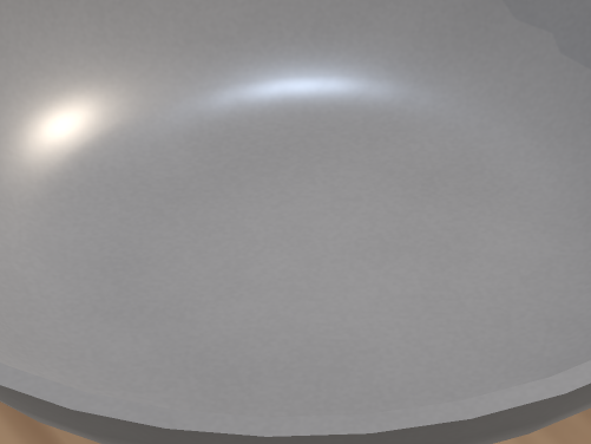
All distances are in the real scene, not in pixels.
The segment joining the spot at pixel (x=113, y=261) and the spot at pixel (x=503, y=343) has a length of 4.8 centimeters.
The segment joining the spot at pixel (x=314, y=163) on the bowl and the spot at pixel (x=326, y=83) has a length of 1.6 centimeters.
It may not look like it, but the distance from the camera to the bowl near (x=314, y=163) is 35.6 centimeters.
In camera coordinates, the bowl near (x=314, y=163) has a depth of 35.6 centimeters.
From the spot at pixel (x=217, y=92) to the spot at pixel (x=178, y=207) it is 2.3 centimeters.
